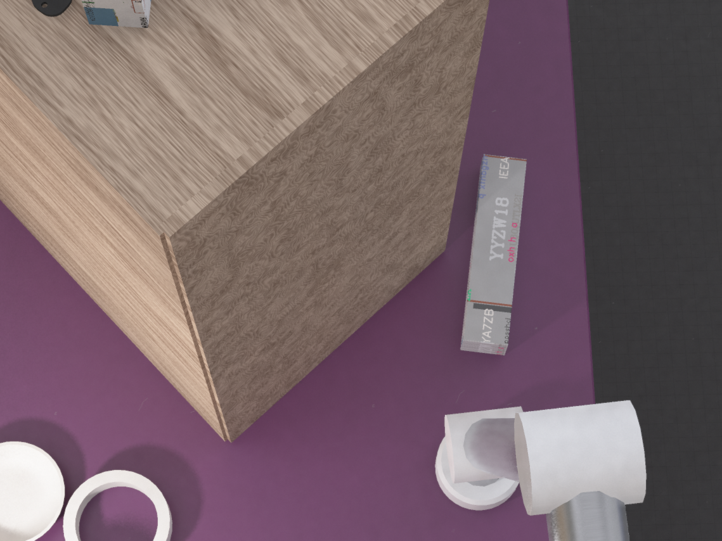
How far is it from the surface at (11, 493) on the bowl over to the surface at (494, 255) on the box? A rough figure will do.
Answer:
0.5 meters.
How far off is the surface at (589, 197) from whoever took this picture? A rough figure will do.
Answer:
2.6 meters.
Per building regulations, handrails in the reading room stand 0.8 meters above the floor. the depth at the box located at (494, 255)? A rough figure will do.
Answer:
1.7 meters.
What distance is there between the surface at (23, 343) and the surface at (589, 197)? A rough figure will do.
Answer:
1.2 meters.
